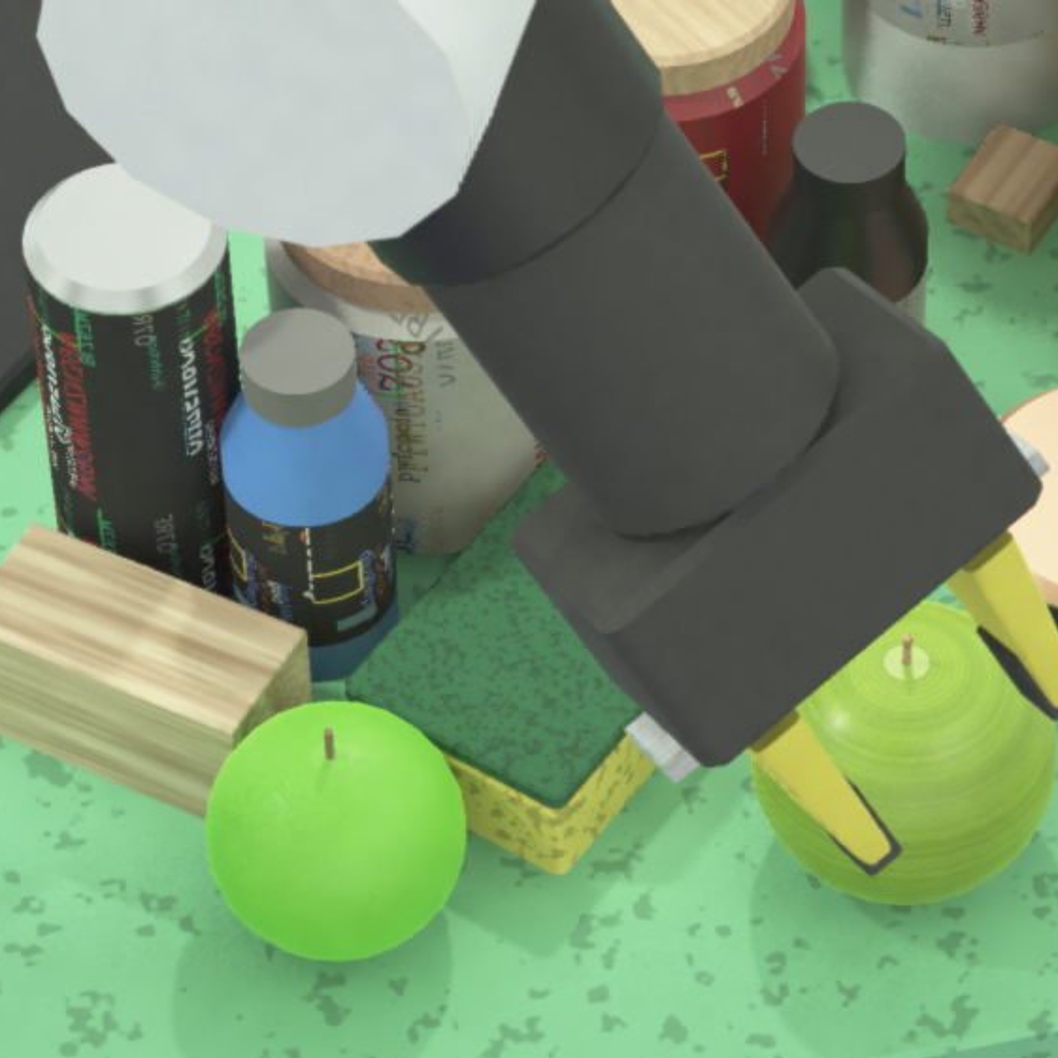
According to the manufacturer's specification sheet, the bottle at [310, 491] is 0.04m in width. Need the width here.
0.04m
